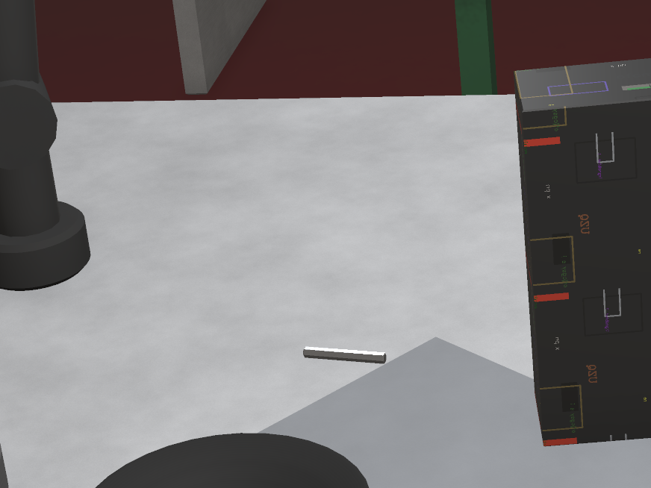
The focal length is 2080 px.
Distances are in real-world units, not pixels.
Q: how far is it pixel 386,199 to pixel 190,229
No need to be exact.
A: 14 centimeters
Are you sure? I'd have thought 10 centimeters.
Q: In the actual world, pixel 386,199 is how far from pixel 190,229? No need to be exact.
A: 14 centimeters
